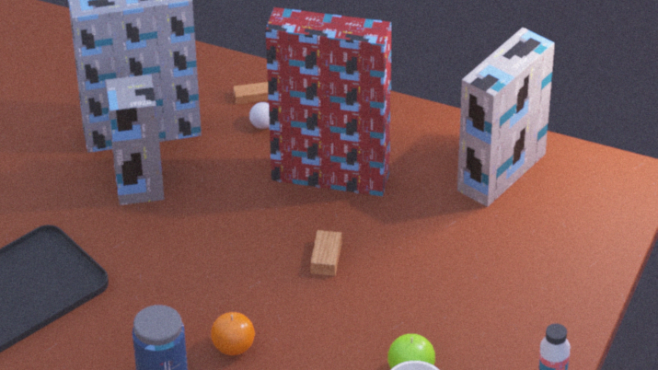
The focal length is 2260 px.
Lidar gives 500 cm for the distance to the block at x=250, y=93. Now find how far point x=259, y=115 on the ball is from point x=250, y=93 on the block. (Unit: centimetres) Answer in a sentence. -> Measured in 3D, the distance from point x=250, y=93 on the block to point x=259, y=115 on the ball is 11 cm.
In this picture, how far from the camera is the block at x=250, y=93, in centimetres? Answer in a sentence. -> The block at x=250, y=93 has a depth from the camera of 500 cm.
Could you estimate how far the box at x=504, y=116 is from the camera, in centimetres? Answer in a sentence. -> The box at x=504, y=116 has a depth from the camera of 461 cm.
